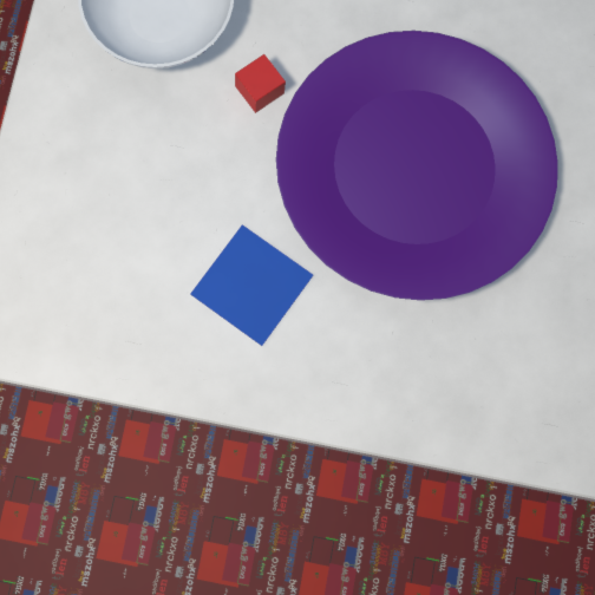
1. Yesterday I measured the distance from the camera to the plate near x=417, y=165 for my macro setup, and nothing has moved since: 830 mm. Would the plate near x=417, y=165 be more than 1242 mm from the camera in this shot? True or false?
false
